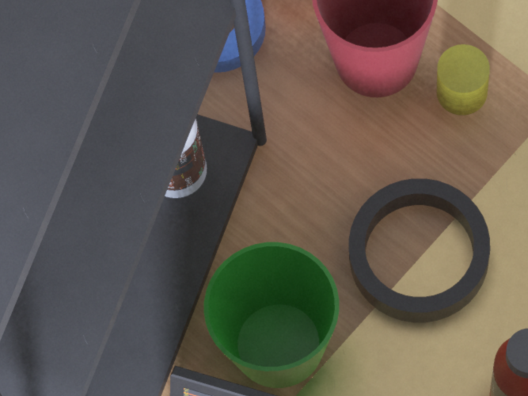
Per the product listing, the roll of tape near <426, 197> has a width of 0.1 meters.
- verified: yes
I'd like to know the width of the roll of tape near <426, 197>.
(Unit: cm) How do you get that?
True size ~ 10.0 cm (as stated)
So the width is 10.0 cm.
